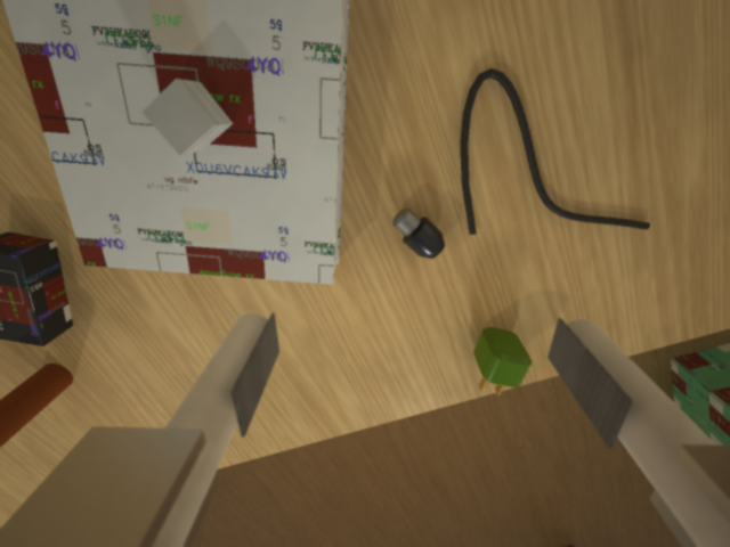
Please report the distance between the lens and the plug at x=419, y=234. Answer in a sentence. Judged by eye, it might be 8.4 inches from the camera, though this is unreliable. The camera is 8.2 inches from the plug at x=419, y=234.
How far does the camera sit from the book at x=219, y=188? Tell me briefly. 7.5 inches, roughly.
